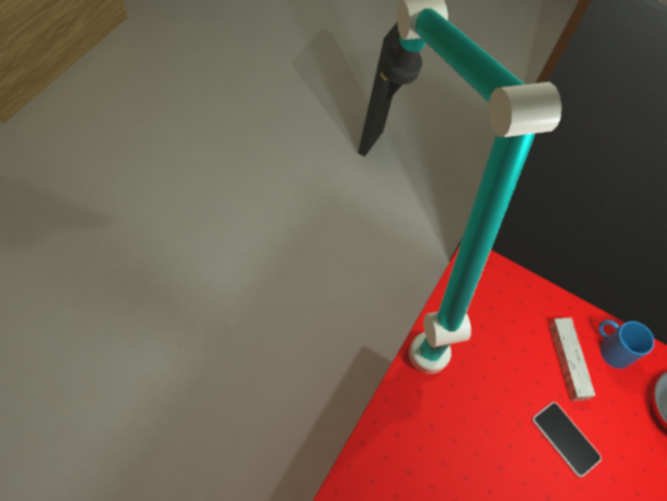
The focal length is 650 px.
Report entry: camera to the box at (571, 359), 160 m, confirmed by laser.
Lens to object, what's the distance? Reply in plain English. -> That 160 m doesn't fit this picture. I'd estimate 156cm.
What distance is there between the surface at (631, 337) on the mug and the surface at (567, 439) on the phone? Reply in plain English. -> Somewhere around 32cm.
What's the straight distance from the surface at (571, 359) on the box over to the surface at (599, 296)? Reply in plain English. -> I'd say 69cm.
